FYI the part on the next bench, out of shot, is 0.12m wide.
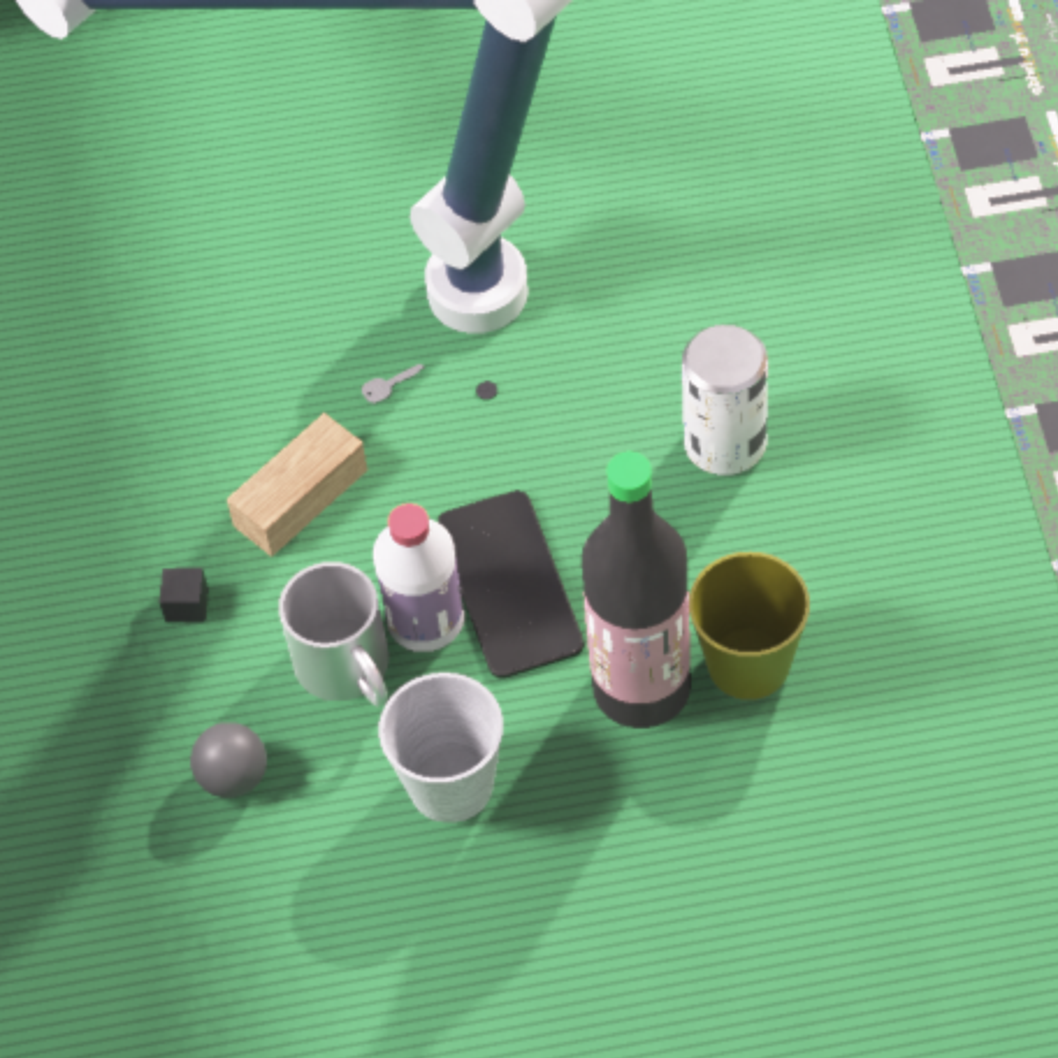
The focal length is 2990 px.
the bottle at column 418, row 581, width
0.06m
